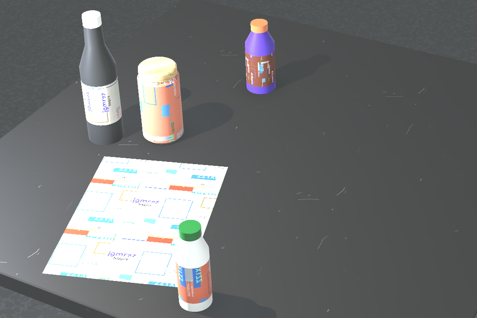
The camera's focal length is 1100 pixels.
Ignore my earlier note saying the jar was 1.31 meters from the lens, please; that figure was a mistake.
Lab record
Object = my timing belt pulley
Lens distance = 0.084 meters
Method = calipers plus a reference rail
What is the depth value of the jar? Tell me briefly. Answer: Roughly 1.79 meters.
